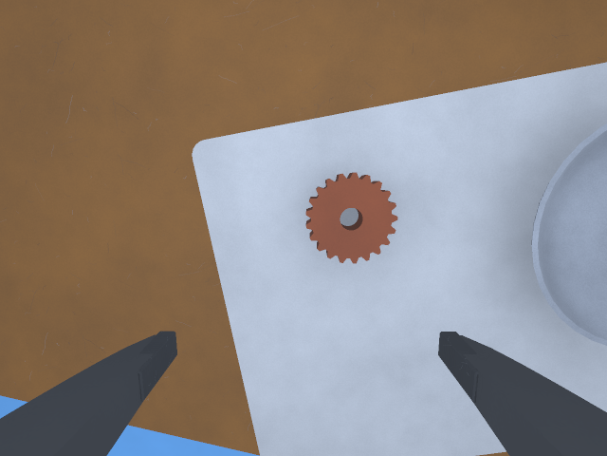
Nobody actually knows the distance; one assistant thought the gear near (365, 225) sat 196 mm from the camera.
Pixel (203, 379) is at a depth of 206 mm.
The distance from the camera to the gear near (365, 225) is 170 mm.
